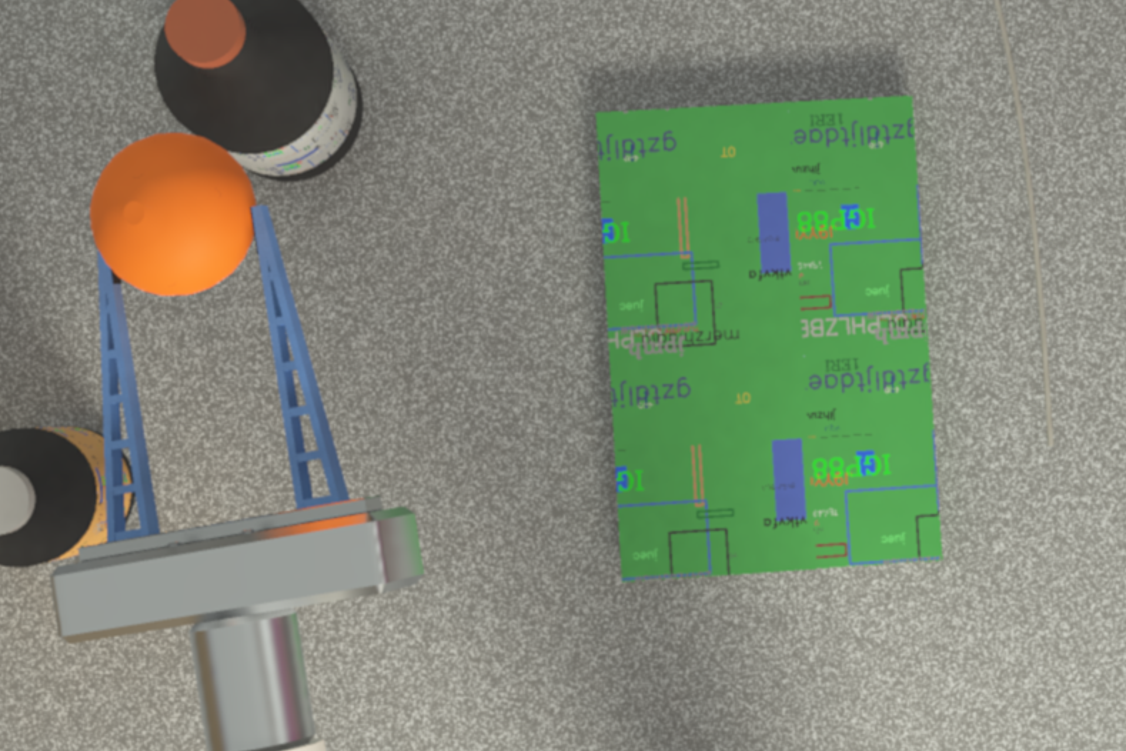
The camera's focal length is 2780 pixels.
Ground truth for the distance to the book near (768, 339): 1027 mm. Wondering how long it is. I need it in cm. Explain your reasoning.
Distance from the camera ~ 102.7 cm (your figure)
Opposite edges: (752, 105), (782, 569)
Size in the image = sqrt((782 - 752)**2 + (569 - 105)**2) = 465 px
Physical size = distance from the camera * size in the image / focal length = 102.7 * 465 / 2780 = 17.2 cm
